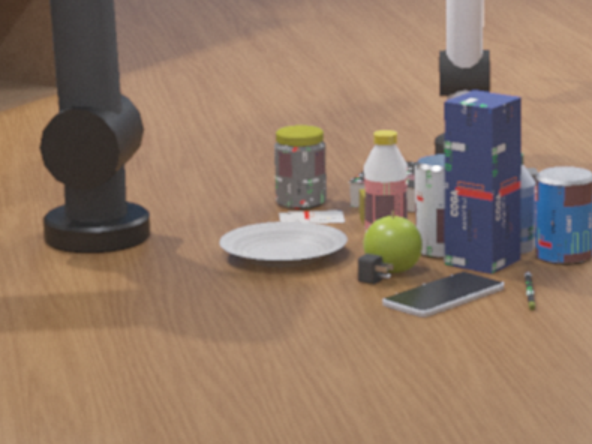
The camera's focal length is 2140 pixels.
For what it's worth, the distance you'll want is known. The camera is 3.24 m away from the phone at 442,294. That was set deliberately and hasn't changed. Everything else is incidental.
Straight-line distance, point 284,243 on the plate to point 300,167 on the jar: 0.22 m.
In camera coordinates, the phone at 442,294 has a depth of 3.24 m.
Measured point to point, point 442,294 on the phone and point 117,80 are 0.67 m apart.
